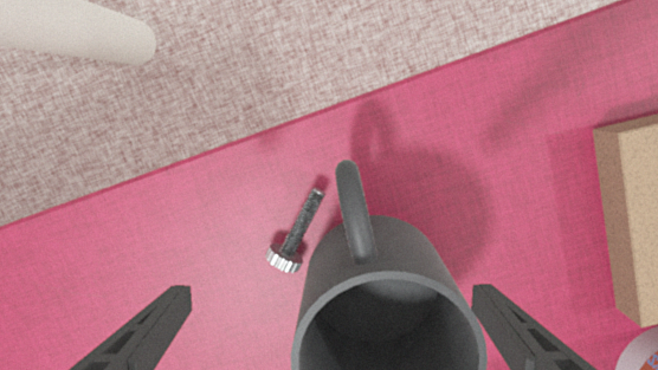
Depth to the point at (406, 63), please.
About 924 mm

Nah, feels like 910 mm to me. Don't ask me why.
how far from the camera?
About 924 mm

